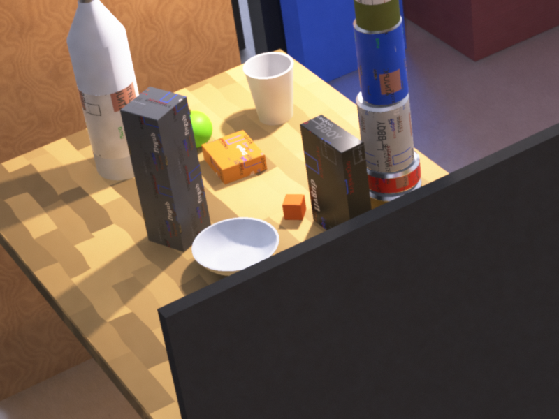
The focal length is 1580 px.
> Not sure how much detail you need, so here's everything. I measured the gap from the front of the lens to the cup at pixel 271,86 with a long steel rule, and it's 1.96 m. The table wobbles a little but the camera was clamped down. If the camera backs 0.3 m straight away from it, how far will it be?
2.26 m.
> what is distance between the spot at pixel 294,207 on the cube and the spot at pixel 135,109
About 0.22 m.
